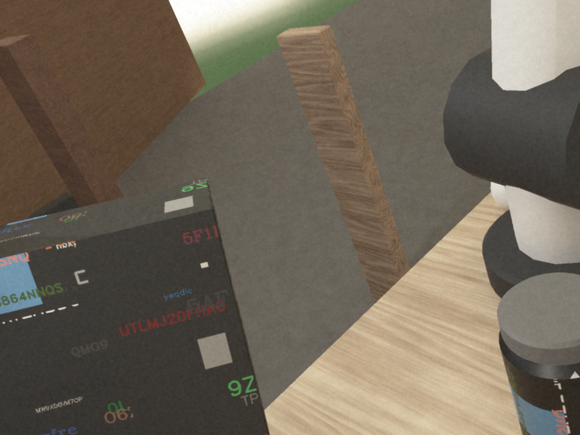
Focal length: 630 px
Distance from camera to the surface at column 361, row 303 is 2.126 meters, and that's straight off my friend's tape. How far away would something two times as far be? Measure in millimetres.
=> 4252 mm.
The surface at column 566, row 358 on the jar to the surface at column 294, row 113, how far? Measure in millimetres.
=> 3685 mm.
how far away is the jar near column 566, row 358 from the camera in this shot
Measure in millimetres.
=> 298 mm.
